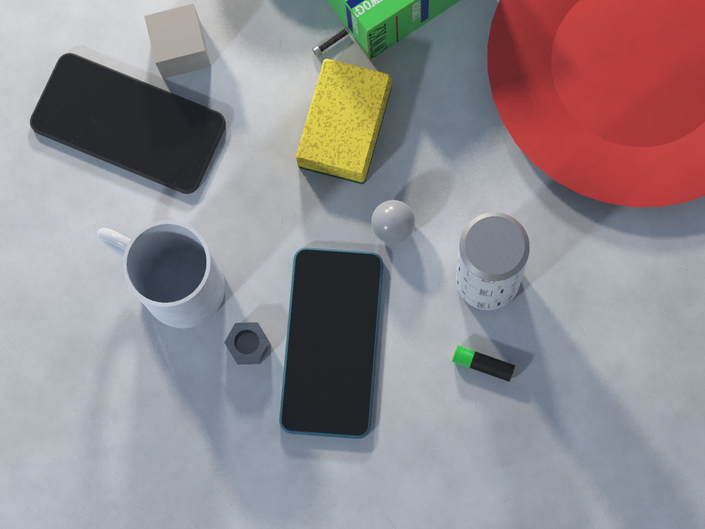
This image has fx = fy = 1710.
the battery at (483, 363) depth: 1.4 metres
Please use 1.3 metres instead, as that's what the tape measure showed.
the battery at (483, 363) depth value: 1.3 metres
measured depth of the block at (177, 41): 1.3 metres
